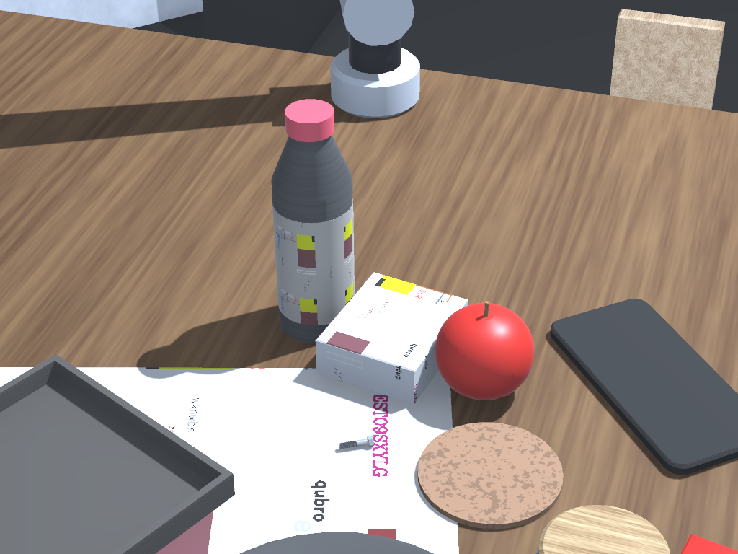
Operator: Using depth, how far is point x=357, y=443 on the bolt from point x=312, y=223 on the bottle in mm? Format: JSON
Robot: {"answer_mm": 140}
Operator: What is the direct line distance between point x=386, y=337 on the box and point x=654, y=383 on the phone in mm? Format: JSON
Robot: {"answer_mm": 171}
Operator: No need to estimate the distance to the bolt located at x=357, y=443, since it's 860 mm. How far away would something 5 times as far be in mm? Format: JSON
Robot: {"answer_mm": 4300}
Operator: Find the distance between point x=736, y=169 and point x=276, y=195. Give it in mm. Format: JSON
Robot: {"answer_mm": 412}
